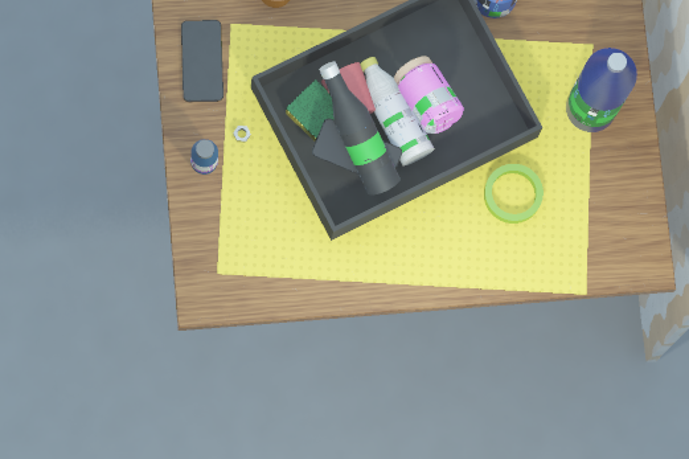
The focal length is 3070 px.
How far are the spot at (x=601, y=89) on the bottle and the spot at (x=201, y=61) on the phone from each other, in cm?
About 70 cm apart.
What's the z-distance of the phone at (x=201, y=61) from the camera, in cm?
Its depth is about 526 cm.
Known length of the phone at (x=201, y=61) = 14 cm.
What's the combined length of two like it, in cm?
That would be 28 cm.
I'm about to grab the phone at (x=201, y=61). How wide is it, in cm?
6 cm wide.
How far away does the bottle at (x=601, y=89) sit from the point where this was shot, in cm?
Depth: 495 cm.
